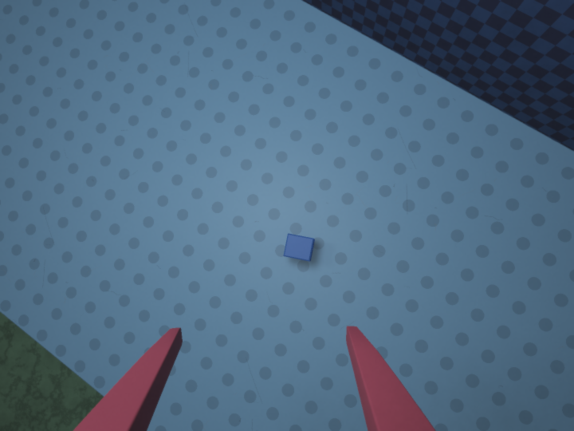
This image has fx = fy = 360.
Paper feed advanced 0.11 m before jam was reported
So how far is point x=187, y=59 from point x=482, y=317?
~0.523 m
